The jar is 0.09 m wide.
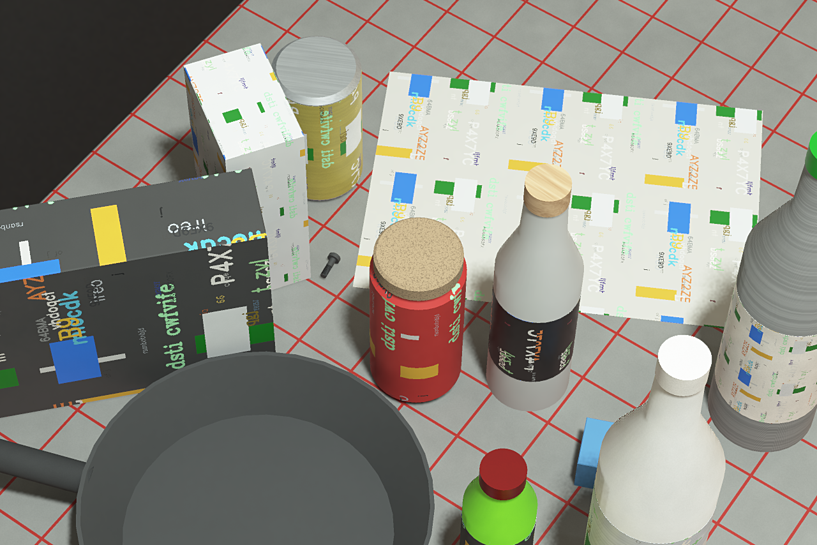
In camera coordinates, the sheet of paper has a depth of 2.31 m.
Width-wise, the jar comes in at 0.09 m.
